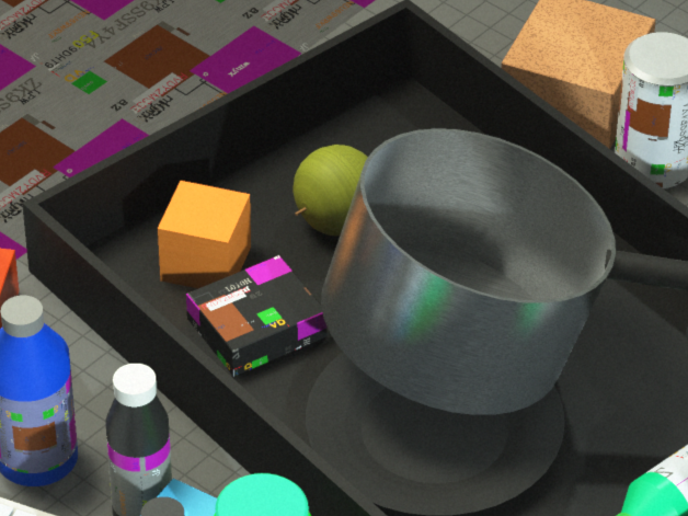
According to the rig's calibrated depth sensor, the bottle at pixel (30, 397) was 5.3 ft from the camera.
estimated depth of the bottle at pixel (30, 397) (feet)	5.3
